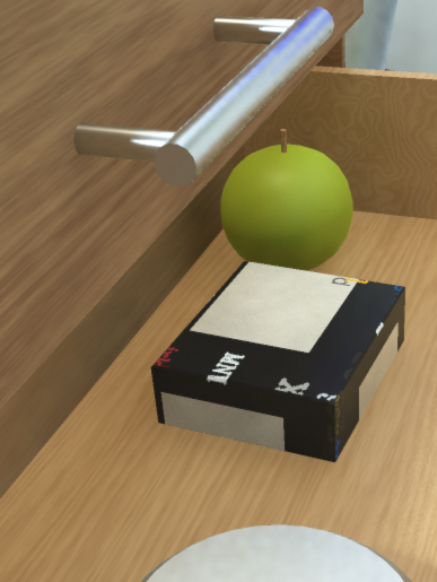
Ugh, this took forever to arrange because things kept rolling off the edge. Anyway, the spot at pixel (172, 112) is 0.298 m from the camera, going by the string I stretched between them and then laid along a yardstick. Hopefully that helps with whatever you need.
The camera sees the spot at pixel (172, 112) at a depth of 0.298 m.
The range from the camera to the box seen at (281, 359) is 0.359 m.
